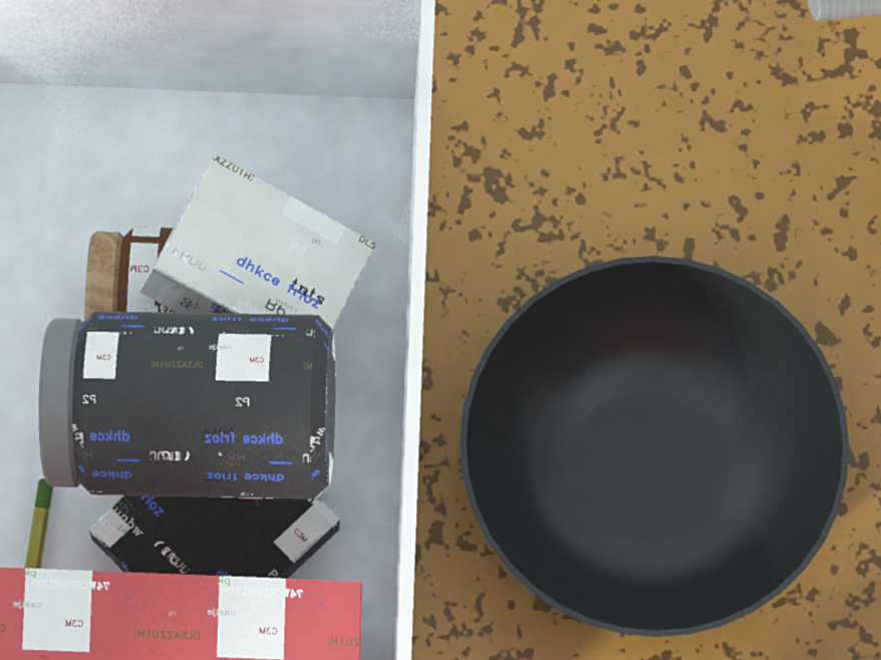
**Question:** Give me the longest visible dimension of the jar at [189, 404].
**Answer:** I'd say 0.13 metres.

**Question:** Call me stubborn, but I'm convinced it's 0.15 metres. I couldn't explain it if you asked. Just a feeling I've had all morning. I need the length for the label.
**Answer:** 0.13 metres.

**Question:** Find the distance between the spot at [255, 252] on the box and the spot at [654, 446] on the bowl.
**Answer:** Straight line: 0.23 metres.

